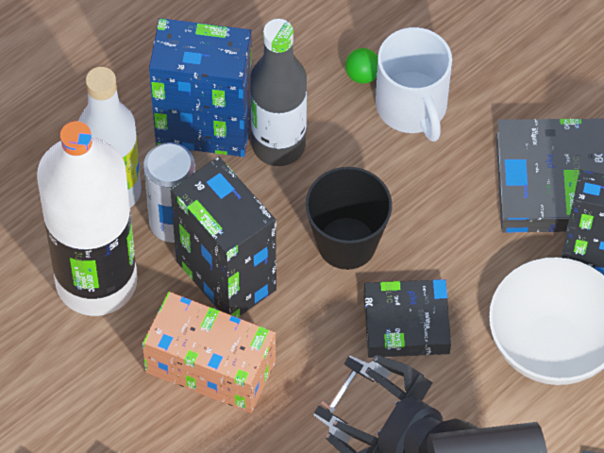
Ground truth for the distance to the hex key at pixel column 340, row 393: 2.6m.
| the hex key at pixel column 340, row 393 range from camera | 2.6m |
